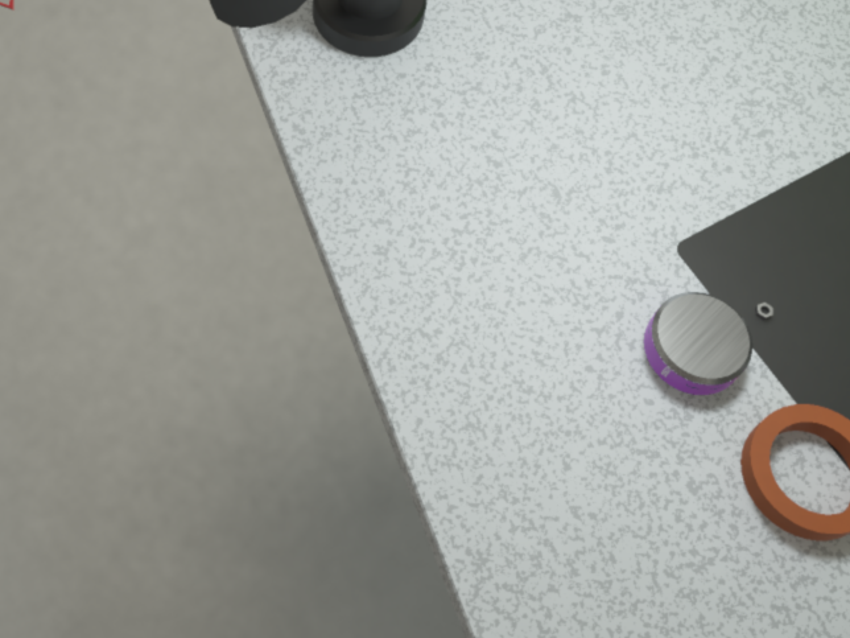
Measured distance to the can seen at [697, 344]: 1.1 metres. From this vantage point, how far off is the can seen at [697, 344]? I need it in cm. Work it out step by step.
Distance ≈ 110.0 cm (given)
So the depth is 110.0 cm.
